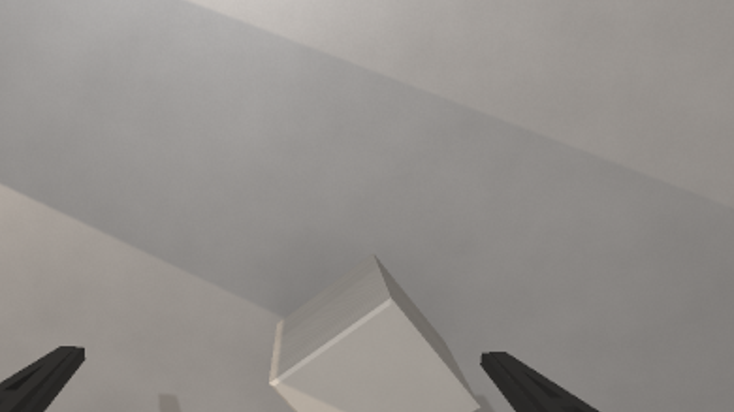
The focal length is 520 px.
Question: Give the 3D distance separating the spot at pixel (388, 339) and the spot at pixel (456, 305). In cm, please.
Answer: 5.6 cm

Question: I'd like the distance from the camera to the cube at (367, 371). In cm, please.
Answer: 15.1 cm

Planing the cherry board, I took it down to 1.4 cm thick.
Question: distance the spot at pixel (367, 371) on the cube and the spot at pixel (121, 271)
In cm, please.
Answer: 10.1 cm

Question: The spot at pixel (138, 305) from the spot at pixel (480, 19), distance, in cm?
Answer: 15.6 cm

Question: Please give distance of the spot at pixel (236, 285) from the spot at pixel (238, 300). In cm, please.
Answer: 0.6 cm

